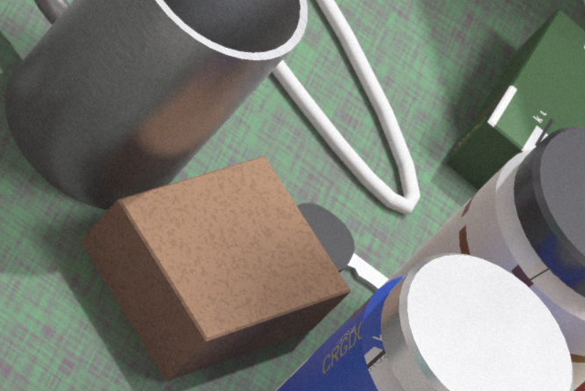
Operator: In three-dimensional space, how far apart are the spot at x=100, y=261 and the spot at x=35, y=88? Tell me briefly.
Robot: I get 0.07 metres.
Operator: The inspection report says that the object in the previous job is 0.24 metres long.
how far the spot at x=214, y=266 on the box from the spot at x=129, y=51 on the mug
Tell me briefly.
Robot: Close to 0.08 metres.
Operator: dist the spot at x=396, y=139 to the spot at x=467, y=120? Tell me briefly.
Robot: About 0.05 metres.
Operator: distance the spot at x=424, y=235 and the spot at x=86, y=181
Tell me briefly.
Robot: It comes to 0.16 metres.
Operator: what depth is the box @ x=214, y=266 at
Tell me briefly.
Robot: Estimated at 1.3 metres.
